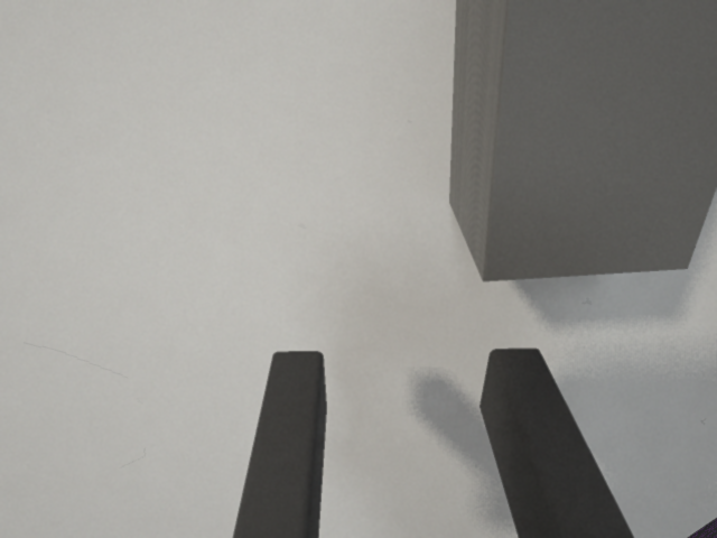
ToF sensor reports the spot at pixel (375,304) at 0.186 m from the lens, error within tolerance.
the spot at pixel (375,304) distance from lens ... 0.186 m
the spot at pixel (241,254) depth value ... 0.174 m
